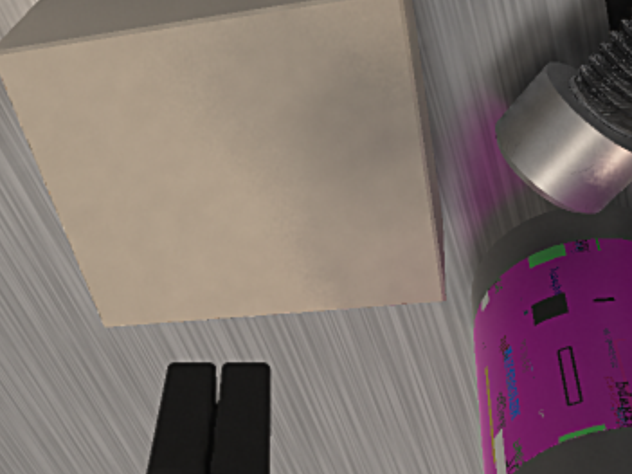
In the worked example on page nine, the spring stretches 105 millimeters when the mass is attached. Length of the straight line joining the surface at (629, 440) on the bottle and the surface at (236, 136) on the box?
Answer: 98 millimeters
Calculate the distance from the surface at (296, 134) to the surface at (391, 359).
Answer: 104 millimeters
